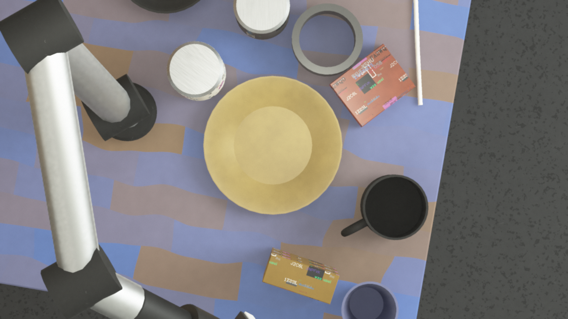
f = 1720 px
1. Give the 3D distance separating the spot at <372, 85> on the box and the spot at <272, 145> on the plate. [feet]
0.5 ft
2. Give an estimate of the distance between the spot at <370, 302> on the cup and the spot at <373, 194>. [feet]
0.5 ft
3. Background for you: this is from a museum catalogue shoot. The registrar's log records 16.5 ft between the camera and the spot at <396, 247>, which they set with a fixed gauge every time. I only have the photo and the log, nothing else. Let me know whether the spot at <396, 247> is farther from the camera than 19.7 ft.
no
